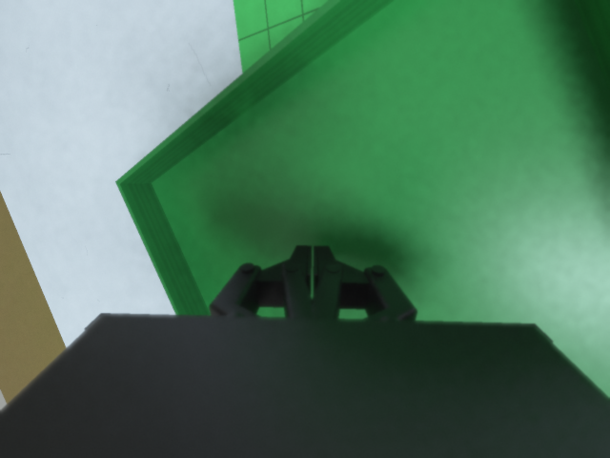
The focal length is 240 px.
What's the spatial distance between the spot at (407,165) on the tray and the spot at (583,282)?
My estimate is 6.9 centimetres.
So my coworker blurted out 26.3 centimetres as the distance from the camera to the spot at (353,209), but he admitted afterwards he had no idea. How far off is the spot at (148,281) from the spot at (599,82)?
My estimate is 23.9 centimetres.
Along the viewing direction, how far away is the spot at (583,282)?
Looks like 8.1 centimetres.
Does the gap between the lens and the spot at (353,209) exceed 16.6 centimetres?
No
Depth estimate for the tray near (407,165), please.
9.4 centimetres from the camera.
